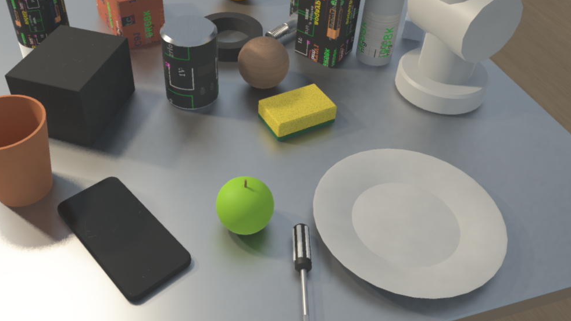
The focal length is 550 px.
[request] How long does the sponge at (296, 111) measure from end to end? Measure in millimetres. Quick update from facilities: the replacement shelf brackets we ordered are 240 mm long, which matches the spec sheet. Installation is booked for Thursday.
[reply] 94 mm.
